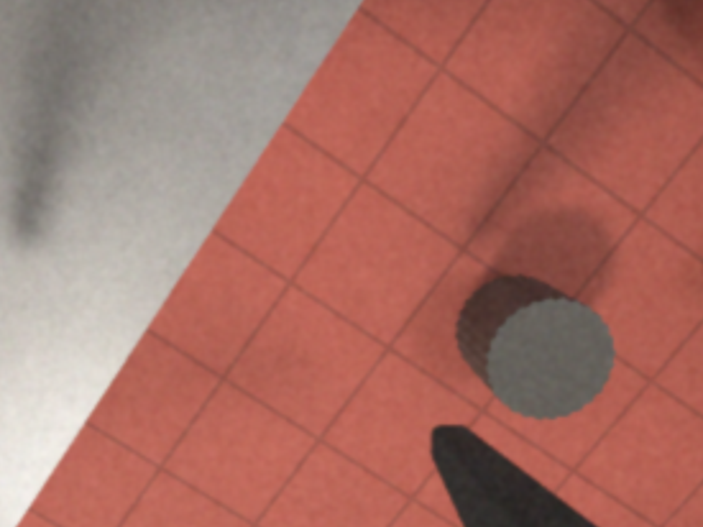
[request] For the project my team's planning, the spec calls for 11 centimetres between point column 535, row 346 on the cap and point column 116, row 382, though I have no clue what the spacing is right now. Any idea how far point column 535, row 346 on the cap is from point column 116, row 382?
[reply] ~10.1 centimetres
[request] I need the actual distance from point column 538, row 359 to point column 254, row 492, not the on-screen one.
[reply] ~8.1 centimetres
